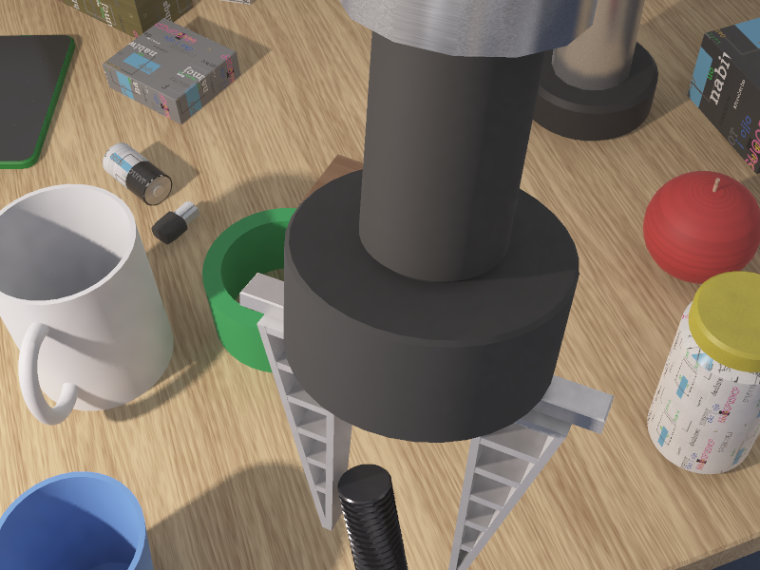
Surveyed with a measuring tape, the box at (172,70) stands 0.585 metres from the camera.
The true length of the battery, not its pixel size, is 0.042 metres.
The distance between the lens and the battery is 0.533 metres.
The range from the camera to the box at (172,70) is 0.585 metres.
